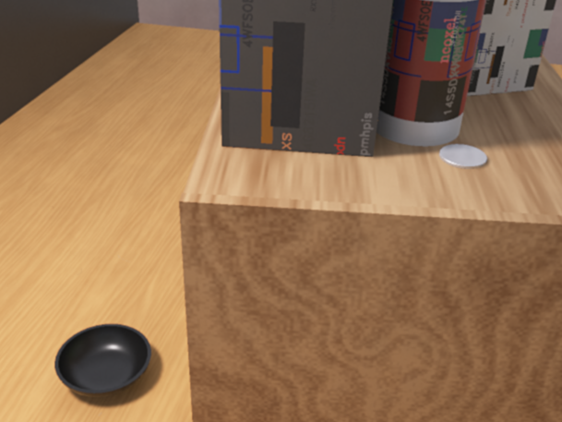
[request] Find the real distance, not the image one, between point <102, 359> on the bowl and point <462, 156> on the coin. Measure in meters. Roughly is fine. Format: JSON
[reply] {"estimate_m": 0.36}
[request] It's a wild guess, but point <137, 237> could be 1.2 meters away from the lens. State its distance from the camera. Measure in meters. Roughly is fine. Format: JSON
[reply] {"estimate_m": 0.74}
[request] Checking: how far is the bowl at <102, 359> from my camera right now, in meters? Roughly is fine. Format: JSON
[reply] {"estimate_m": 0.57}
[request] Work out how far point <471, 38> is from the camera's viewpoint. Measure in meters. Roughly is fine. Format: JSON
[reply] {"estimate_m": 0.36}
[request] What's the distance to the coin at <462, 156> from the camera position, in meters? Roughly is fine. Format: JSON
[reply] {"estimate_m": 0.37}
